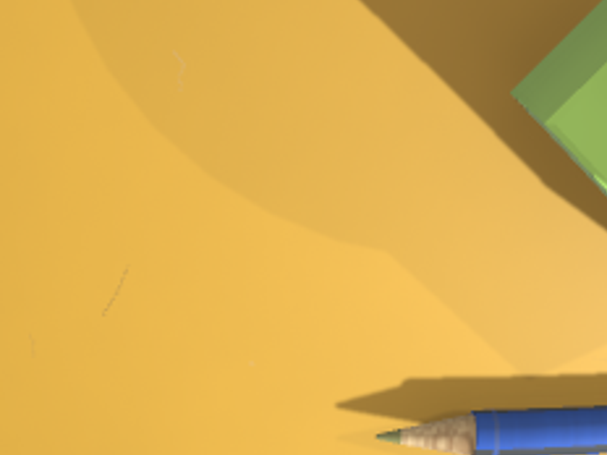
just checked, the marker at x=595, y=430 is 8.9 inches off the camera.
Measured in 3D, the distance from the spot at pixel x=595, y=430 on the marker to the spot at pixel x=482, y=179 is 3.2 inches.
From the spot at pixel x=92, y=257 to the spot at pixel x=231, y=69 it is 2.5 inches.
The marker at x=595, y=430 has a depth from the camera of 8.9 inches.
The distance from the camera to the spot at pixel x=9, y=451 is 9.8 inches.
